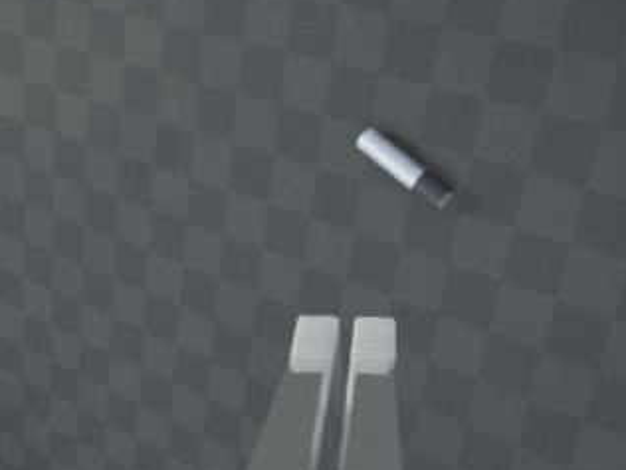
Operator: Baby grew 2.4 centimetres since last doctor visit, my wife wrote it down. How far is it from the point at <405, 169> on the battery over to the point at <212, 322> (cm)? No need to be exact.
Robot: About 14 centimetres
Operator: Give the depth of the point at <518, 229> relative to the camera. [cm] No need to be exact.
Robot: About 27 centimetres
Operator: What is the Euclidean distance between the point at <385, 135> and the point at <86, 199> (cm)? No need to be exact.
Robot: About 19 centimetres
